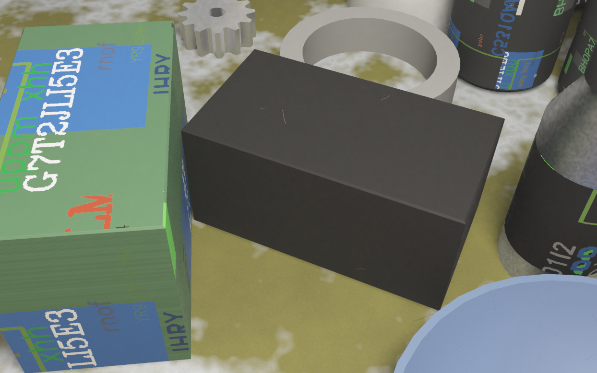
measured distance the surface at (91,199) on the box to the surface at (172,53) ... 8.5 centimetres
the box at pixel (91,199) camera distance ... 21.3 centimetres
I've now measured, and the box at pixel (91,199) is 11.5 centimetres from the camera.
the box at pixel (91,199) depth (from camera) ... 11.5 centimetres
